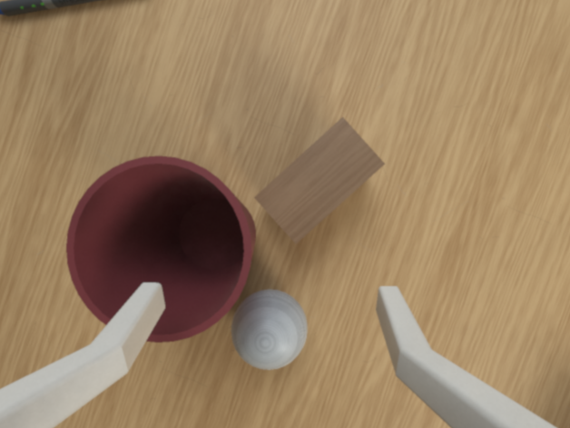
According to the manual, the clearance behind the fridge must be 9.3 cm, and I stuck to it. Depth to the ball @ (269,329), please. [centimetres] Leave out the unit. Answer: 17.3
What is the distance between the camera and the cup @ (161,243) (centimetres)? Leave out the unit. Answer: 19.5
